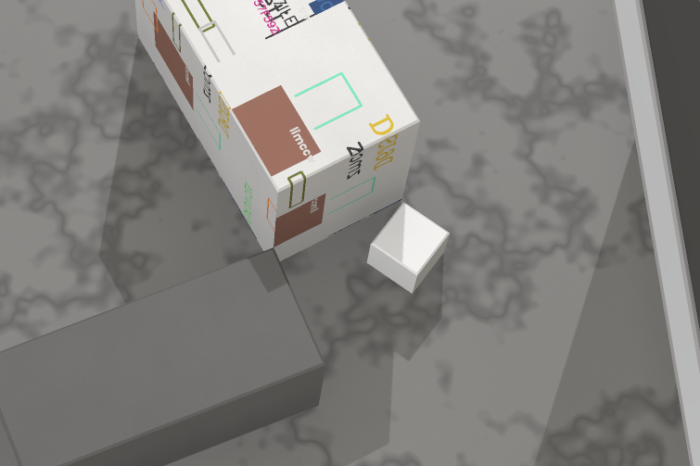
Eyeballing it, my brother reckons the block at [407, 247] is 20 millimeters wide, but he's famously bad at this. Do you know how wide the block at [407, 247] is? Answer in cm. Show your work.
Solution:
Depth: about 77.0 cm
Endpoints: (381, 229), (433, 265)
Size in pixels = sqrt((433 - 381)^2 + (265 - 229)^2) = 63 px
Focal length: about 2010 px
Physical size = depth * size in pixels / focal length = 77.0 * 63 / 2010 = 2.4 cm
